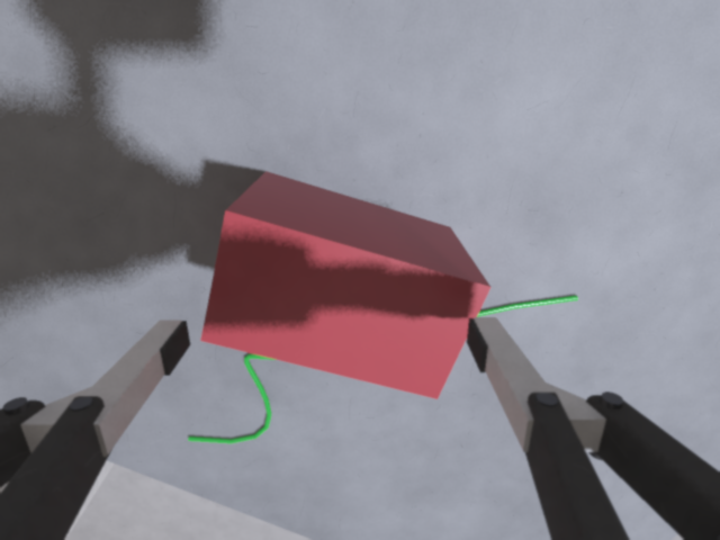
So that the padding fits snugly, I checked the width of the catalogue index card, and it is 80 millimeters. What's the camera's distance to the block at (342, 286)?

approximately 153 millimeters

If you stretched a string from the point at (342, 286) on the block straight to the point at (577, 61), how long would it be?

approximately 147 millimeters

